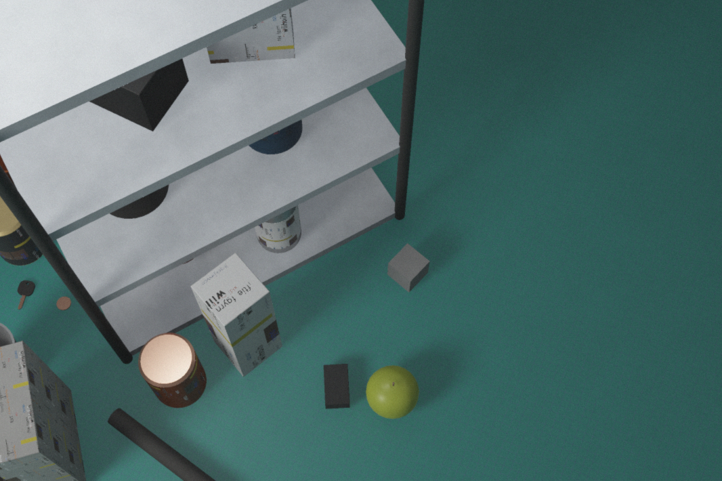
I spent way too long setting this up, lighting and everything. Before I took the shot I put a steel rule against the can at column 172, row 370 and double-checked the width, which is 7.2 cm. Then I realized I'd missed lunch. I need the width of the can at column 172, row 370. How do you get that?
Actual size = 7.2 cm (your figure)
Answer: 7.2 cm
